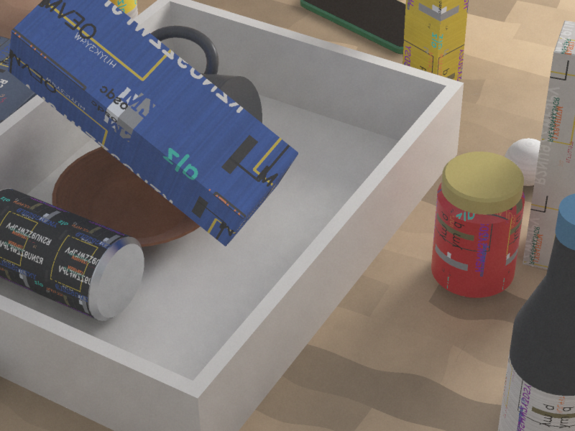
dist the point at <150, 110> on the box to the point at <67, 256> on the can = 0.123 m
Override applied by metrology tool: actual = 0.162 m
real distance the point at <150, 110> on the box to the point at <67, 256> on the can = 0.162 m
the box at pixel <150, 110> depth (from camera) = 1.174 m
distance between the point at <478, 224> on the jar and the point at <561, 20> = 0.572 m
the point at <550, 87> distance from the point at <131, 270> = 0.437 m
